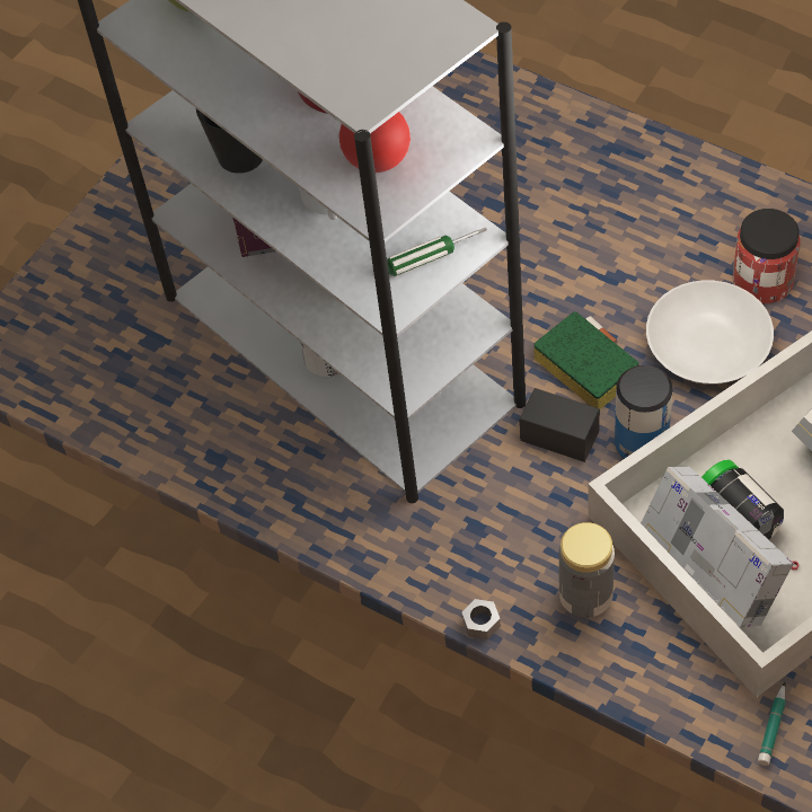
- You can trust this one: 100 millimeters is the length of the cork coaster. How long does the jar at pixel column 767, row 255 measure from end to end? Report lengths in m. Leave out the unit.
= 0.12
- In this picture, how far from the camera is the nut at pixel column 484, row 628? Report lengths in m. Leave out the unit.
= 2.15
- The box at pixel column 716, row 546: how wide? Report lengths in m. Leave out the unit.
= 0.09
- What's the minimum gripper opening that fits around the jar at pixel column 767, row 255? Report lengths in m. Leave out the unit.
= 0.08
